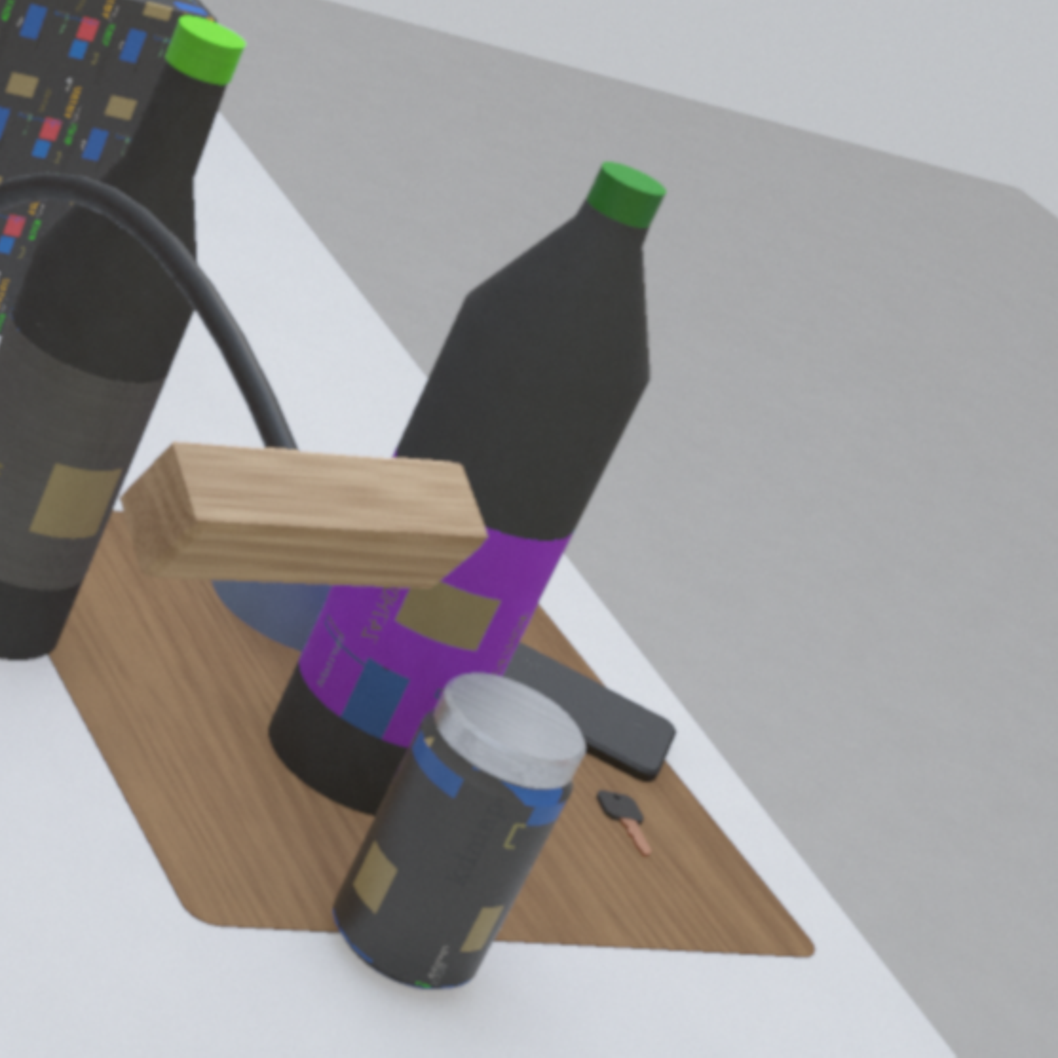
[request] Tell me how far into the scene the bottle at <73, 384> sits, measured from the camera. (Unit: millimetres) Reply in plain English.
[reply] Roughly 1129 mm from the viewpoint.
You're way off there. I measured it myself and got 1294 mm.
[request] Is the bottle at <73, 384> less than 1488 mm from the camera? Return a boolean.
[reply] true
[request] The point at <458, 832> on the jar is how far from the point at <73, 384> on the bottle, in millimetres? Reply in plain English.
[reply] I get 293 mm.
